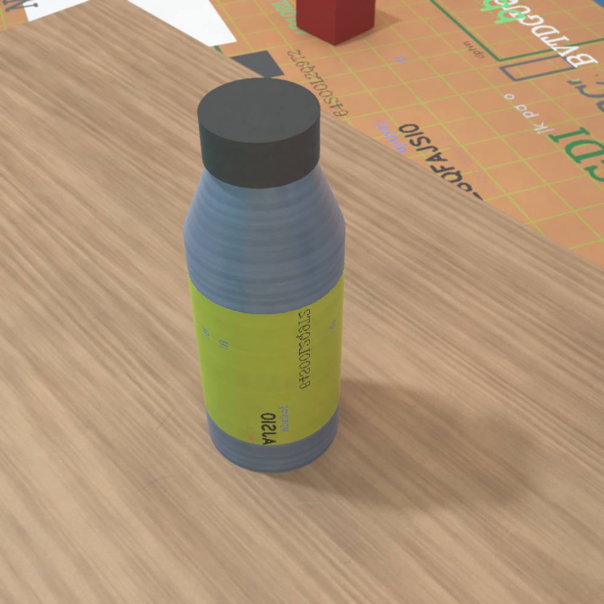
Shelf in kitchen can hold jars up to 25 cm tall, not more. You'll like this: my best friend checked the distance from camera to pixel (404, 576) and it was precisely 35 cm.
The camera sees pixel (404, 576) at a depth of 35 cm.
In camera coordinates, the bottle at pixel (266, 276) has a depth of 30.6 cm.
